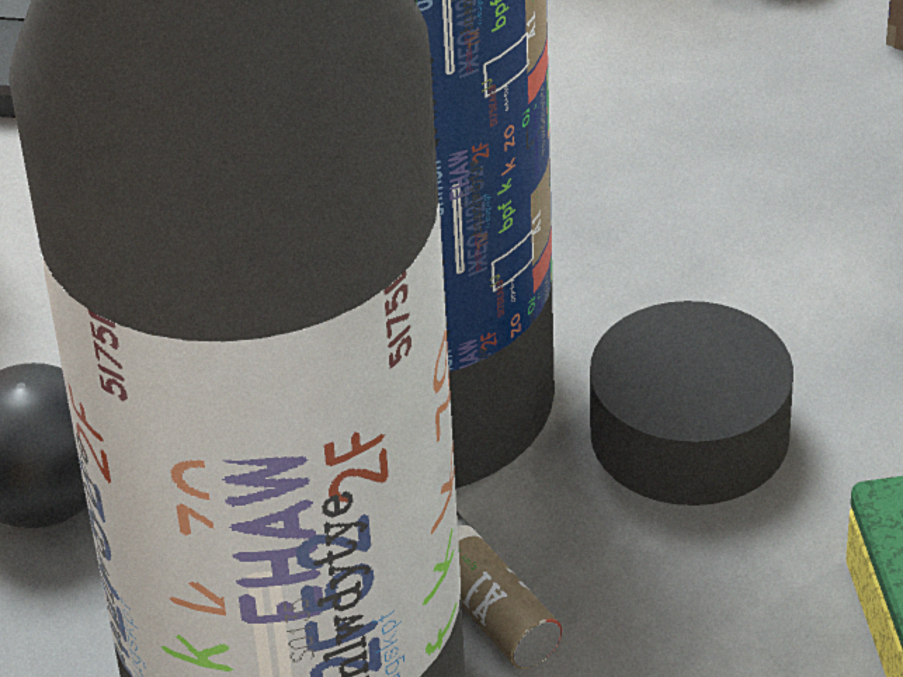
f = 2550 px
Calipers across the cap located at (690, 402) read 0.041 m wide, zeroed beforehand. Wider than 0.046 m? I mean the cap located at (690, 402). no
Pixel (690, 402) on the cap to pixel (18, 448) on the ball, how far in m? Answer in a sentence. The segment joining pixel (690, 402) on the cap and pixel (18, 448) on the ball has a length of 0.135 m.
